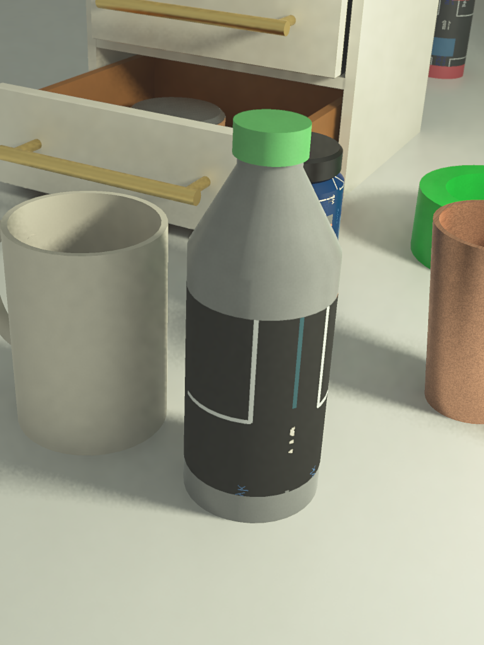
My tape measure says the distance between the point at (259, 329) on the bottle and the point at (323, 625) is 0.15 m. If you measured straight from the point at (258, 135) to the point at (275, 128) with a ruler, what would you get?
about 0.01 m
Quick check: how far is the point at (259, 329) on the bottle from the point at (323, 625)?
0.15 m
